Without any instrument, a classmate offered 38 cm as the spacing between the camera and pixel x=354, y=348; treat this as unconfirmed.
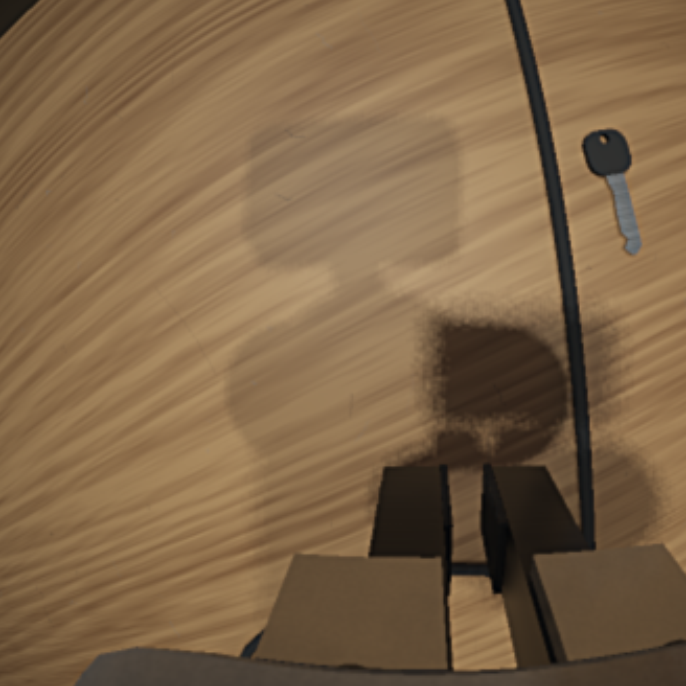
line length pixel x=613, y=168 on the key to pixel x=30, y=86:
28.2 cm.
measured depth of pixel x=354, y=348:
17.9 cm.
